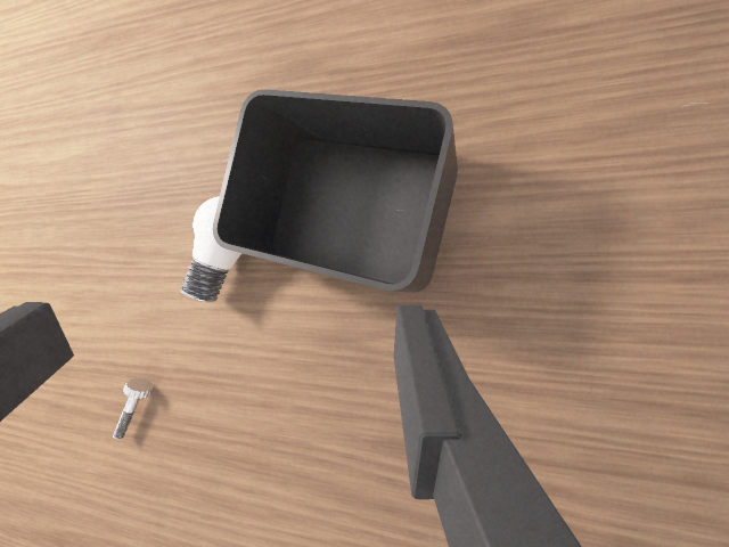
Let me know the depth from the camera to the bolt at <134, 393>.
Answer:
25.8 centimetres
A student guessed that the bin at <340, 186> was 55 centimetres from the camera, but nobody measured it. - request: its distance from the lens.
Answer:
23.4 centimetres
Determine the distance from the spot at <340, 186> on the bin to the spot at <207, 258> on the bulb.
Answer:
10.1 centimetres
